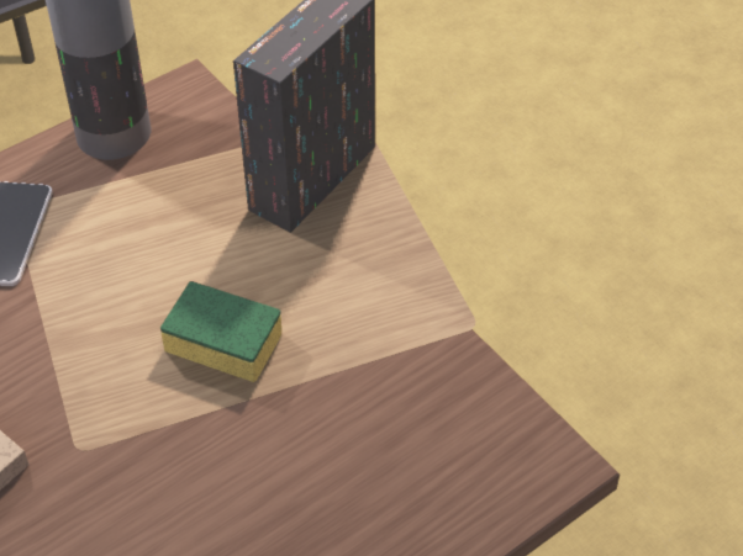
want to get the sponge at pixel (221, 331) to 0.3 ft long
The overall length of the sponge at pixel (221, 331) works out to 0.4 ft.
